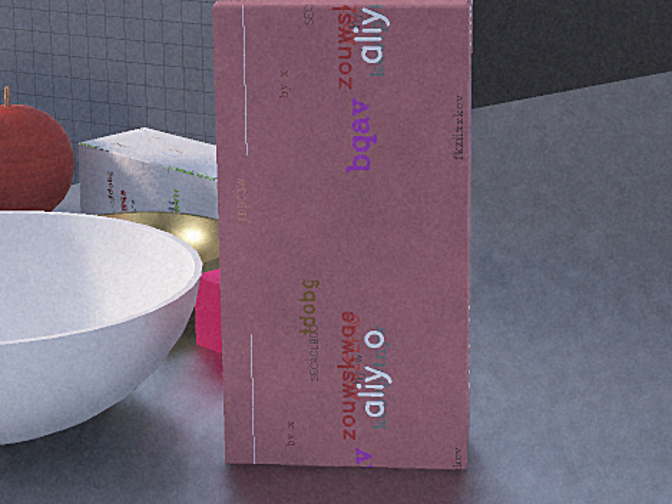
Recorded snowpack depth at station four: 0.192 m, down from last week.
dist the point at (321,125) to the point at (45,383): 0.137 m.
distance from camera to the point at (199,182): 1.098 m.
